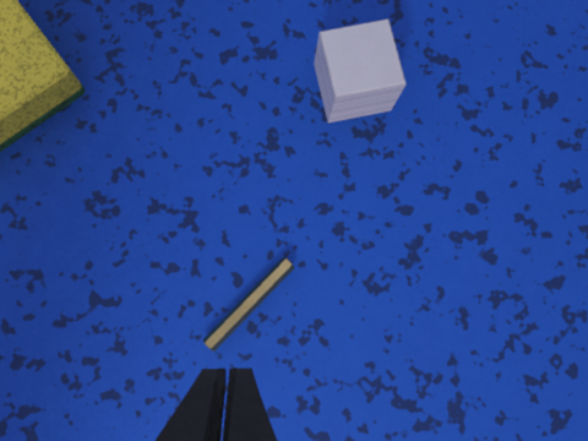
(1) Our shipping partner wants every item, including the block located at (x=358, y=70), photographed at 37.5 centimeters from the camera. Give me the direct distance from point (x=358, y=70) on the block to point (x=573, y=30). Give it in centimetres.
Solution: 15.6 centimeters
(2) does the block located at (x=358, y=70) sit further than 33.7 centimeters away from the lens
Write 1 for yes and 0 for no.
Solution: 0
